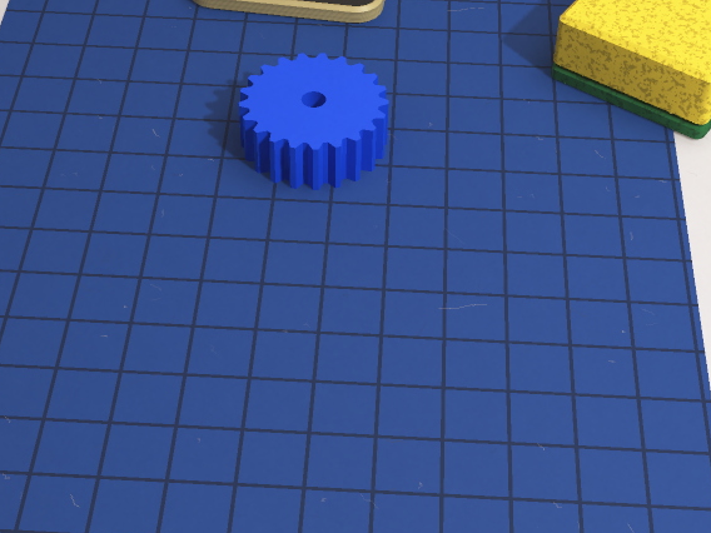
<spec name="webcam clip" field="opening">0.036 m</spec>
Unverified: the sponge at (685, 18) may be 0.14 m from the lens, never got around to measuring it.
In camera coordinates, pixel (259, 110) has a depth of 0.51 m.
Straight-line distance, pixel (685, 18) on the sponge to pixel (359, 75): 0.12 m.
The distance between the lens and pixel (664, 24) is 0.531 m.
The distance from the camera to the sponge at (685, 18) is 0.534 m.
